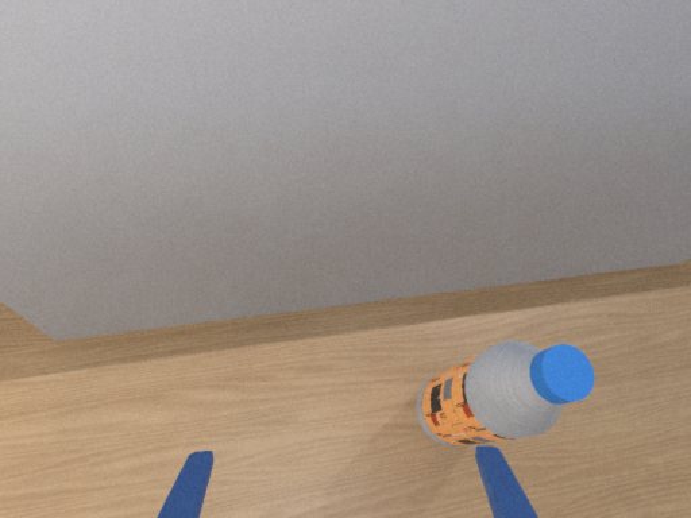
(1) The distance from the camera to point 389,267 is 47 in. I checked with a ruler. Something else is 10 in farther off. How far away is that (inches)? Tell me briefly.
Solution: Going by the figure you gave, it's 57 in.
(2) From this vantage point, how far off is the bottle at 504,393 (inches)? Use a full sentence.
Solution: The bottle at 504,393 has a depth from the camera of 12.1 in.
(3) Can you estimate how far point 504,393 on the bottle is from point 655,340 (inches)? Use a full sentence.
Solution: A string stretched from point 504,393 on the bottle to point 655,340 would measure 10.9 in.
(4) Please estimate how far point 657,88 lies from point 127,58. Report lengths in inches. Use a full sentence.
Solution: The vector from point 657,88 to point 127,58 has a length of 25.4 in.
